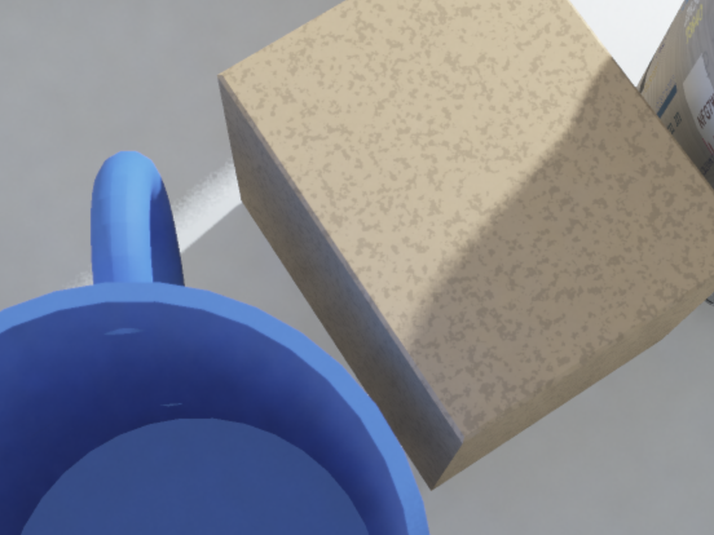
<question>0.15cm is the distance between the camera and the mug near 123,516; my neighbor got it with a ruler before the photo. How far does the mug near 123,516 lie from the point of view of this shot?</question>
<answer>About 30.8cm, going by the photo. Is 0.15cm a typo?</answer>
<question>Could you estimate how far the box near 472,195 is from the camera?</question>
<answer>Around 25.2cm.</answer>
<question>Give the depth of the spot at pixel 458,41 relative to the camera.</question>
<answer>Around 26cm.</answer>
